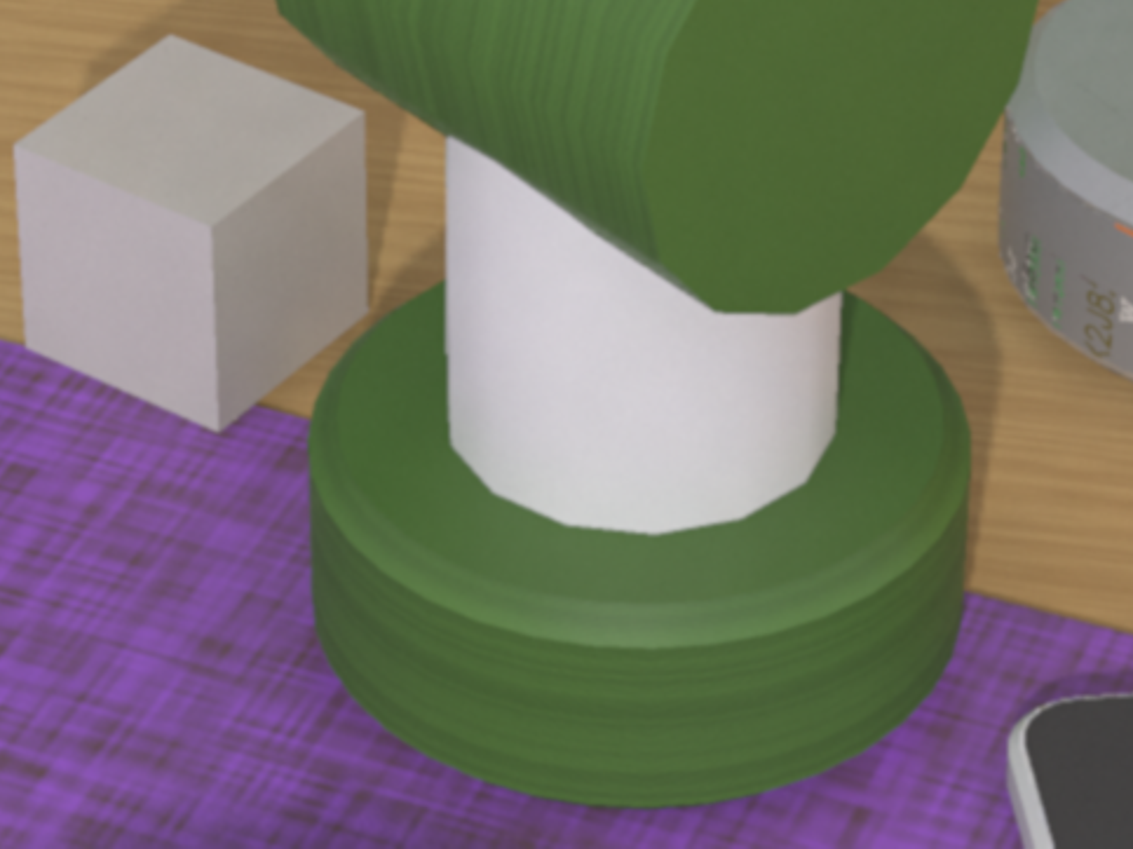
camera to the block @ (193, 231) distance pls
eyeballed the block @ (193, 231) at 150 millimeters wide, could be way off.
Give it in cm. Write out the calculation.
True span ≈ 5.9 cm
Edge pixels: (15, 161), (366, 302)
Span in the image = √((366 − 15)² + (302 − 161)²) = 378 px
Focal length ≈ 5200 px
Distance from the camera = focal length × true span / span in the image = 5200 × 5.9 / 378 = 81.2 cm
